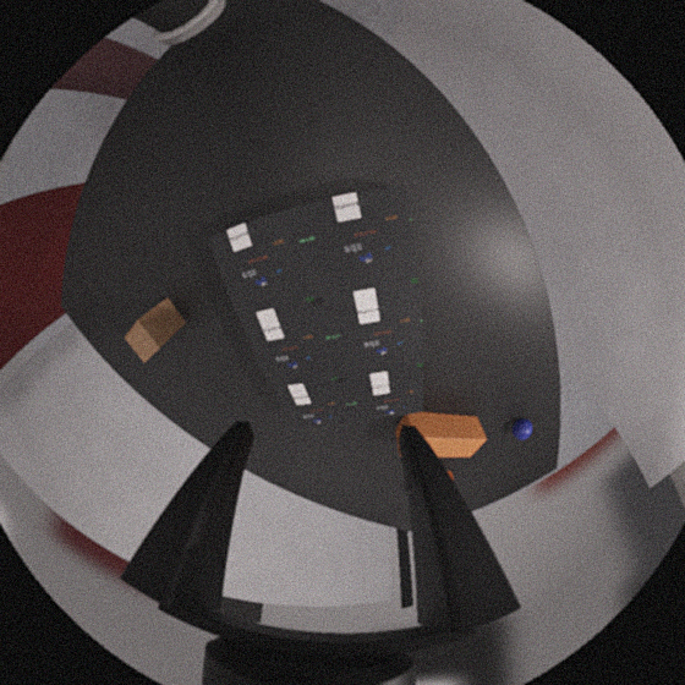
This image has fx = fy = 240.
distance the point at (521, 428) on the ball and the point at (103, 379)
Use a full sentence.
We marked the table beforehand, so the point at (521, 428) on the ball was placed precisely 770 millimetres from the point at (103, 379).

The vector from the point at (521, 428) on the ball to the point at (103, 379) has a length of 770 millimetres.

